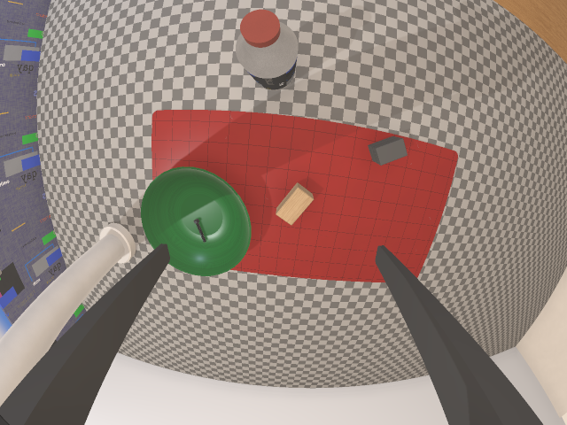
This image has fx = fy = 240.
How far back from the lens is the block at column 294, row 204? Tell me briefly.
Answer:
About 14.2 inches.
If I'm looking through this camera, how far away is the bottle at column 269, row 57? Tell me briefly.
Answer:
Around 7 inches.
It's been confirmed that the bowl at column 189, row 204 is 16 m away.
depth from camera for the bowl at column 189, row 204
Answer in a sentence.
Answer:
That 16 m doesn't fit this picture. I'd estimate 15.5 inches.
